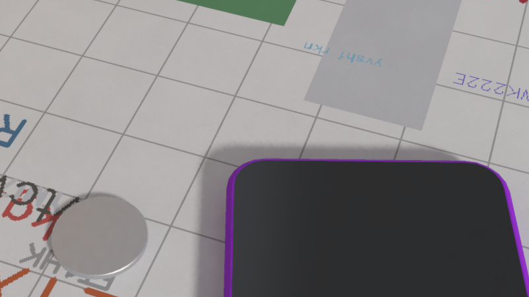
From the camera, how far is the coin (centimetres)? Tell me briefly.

Roughly 22 centimeters.

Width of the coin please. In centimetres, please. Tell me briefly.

I'd say 2.4 centimeters.

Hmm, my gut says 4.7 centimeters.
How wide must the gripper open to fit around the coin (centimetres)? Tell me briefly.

That'd be about 2.4 centimeters.

